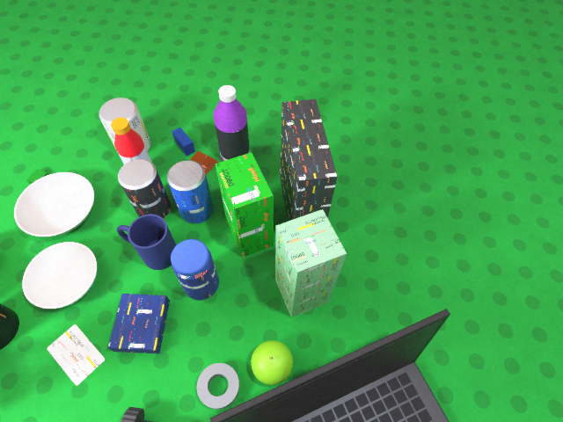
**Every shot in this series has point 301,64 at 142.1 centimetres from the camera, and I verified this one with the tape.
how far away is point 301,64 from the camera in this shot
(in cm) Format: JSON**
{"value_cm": 142.1}

